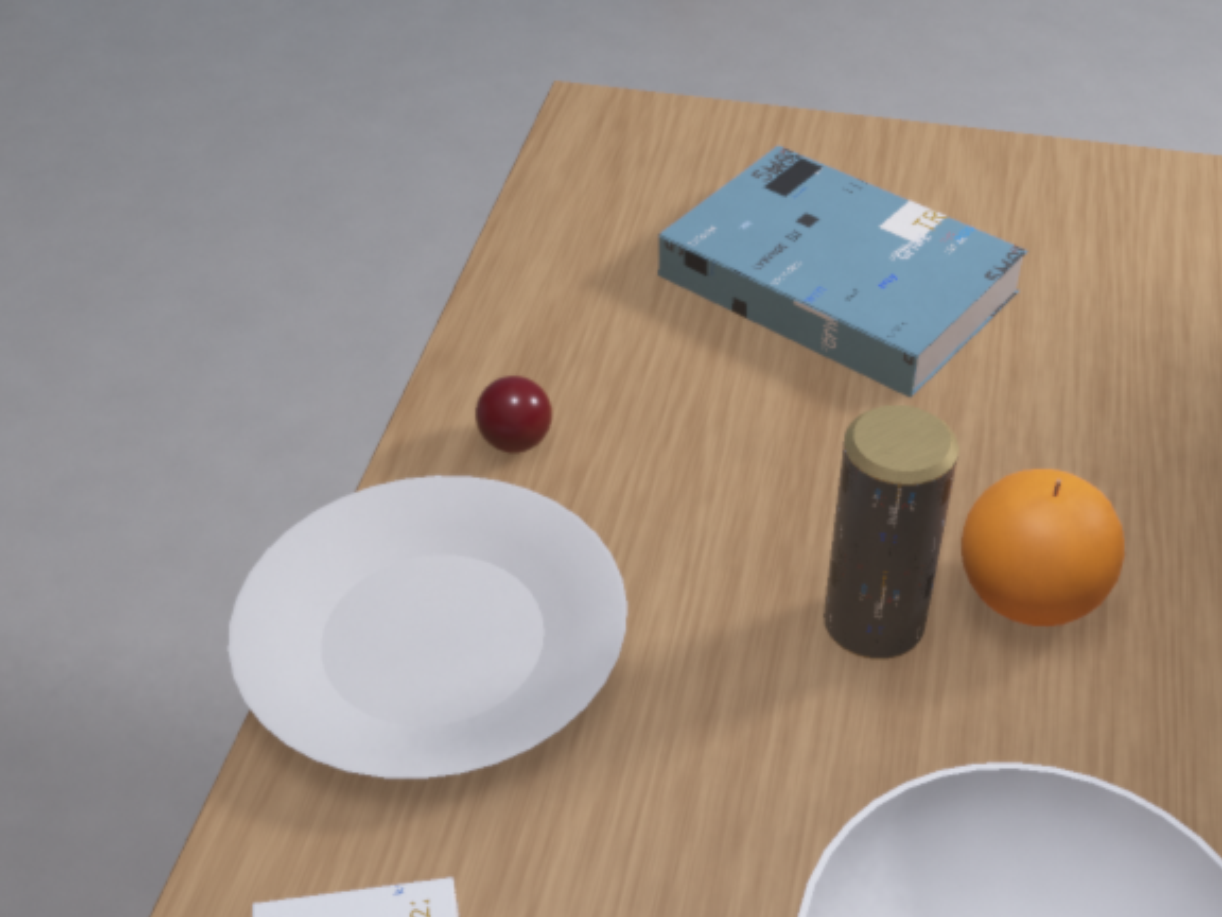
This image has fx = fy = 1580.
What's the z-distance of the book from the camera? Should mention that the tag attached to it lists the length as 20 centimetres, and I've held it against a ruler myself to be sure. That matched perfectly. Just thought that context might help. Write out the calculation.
True size = 20.0 cm (as stated)
Edge pixels: (704, 202), (978, 328)
Size in pixels = √((978 - 704)² + (328 - 202)²) = 302 px
Distance from the camera = focal length · true size / size in pixels = 1580 · 20.0 / 302 = 104.6 cm
